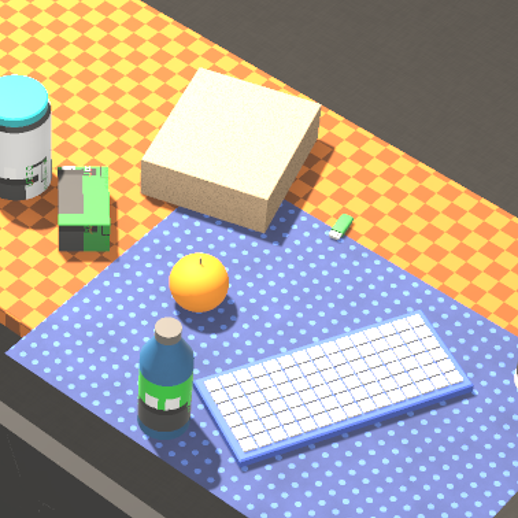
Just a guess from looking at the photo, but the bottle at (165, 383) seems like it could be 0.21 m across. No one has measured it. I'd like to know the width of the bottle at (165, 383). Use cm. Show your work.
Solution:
Distance ≈ 236.6 cm
Edges: (138, 376), (193, 380)
Apparent span = √((193 − 138)² + (380 − 376)²) = 55 px
Focal length ≈ 2120 px
True span = distance × apparent span ÷ focal length = 236.6 × 55 ÷ 2120 = 6.1 cm
